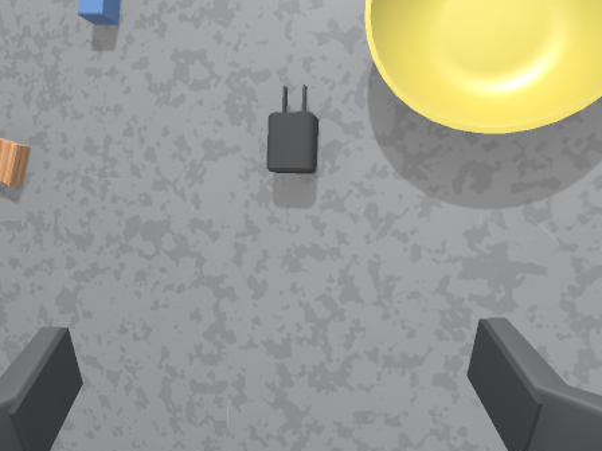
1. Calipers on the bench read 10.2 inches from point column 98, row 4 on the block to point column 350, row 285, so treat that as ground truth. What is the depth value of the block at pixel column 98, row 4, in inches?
The depth is 12.1 inches.
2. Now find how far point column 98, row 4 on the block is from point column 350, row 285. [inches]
It comes to 10.2 inches.
